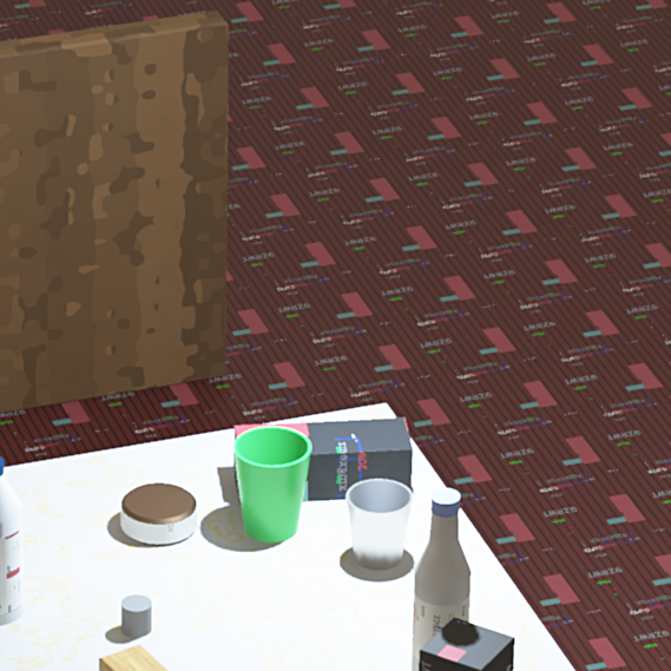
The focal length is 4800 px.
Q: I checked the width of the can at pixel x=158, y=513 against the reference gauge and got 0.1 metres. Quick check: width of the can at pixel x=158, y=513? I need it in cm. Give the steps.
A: Actual span ≈ 10.0 cm (as stated)
So the width is 10.0 cm.
